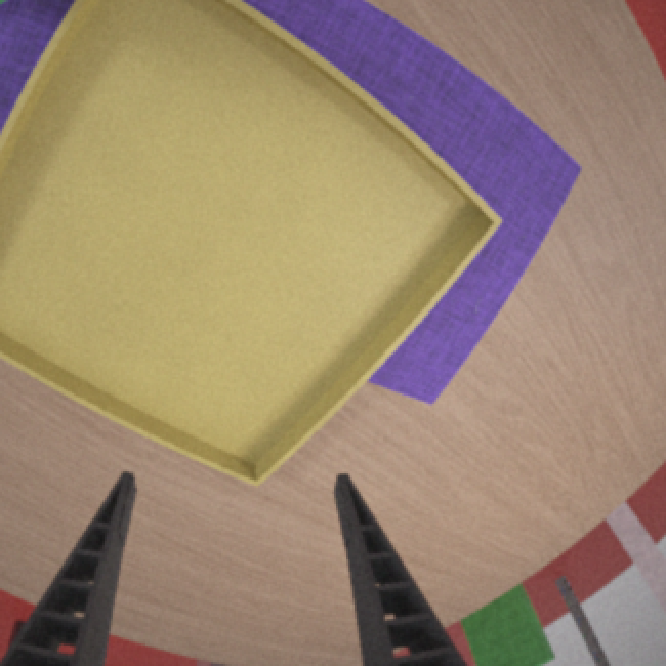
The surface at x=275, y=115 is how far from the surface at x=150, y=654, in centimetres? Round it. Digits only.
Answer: 287
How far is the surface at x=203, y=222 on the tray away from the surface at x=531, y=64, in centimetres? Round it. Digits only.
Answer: 26
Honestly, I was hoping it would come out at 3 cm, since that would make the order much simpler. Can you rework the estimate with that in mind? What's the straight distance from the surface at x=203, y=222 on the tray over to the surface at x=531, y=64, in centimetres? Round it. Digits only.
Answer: 26
